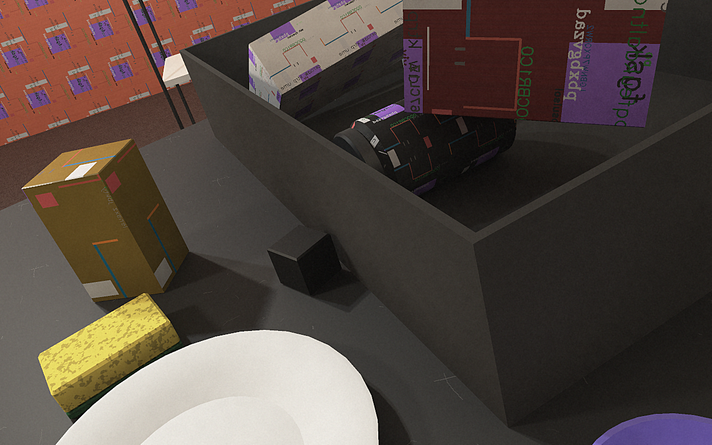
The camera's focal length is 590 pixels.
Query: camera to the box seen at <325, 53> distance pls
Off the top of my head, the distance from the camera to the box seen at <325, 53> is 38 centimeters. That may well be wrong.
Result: 60.4 centimeters.
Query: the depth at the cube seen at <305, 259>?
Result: 43.7 centimeters.
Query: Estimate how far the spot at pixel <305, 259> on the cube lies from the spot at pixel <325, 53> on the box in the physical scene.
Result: 26 centimeters.
